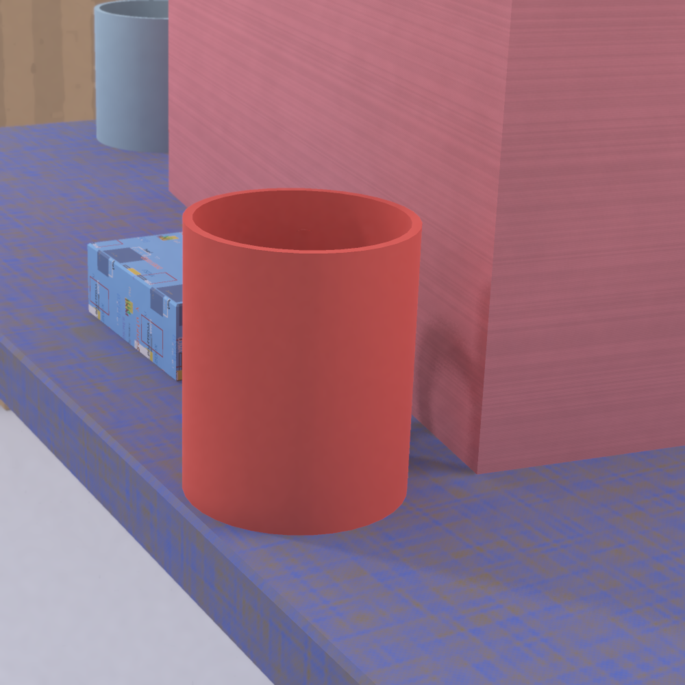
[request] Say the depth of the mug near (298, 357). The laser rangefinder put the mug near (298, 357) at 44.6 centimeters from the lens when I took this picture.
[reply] 44.6 centimeters
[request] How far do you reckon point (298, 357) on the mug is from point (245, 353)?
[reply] 1.6 centimeters
